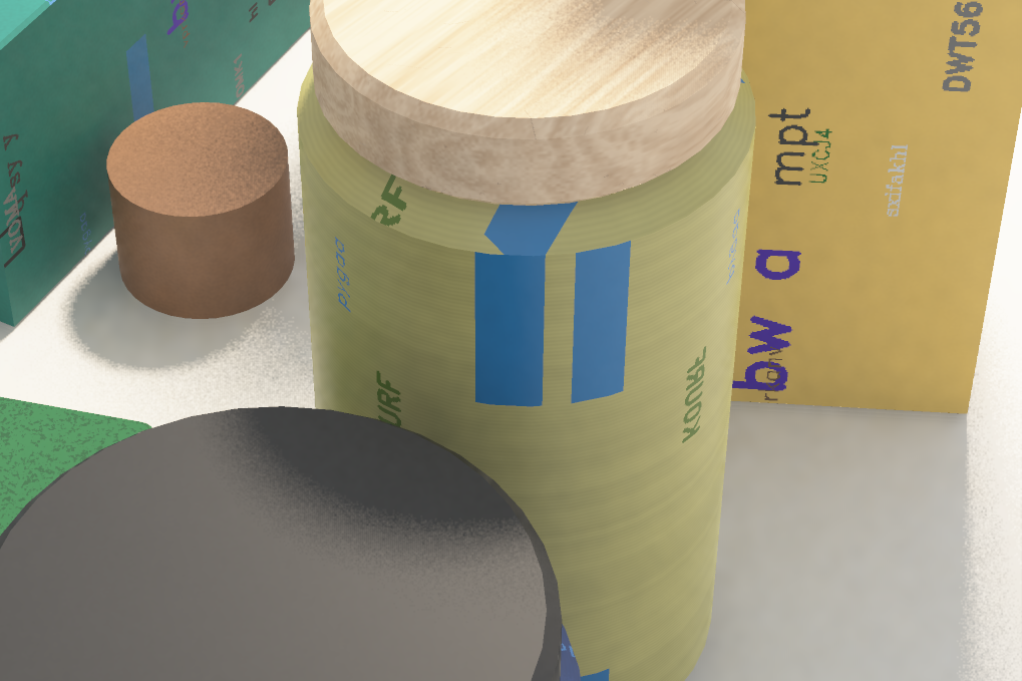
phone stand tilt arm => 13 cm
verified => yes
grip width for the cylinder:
3.5 cm.
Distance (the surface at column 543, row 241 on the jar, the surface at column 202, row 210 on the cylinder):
15.5 cm.
